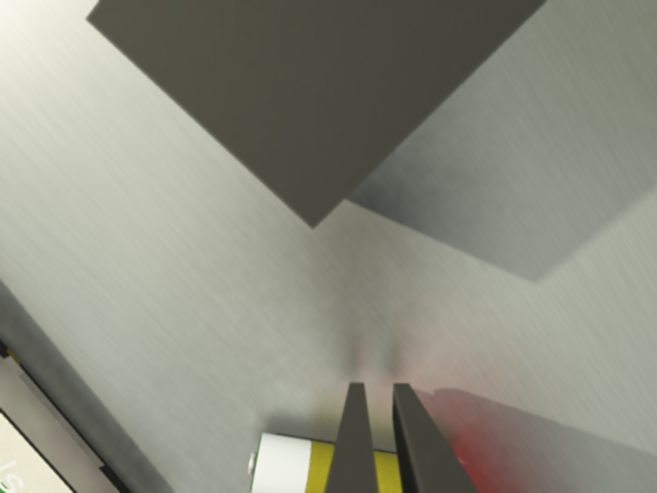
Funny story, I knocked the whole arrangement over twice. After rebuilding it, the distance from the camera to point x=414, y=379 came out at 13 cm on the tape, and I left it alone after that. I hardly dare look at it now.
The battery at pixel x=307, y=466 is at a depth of 12.5 cm.
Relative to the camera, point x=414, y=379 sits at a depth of 13 cm.
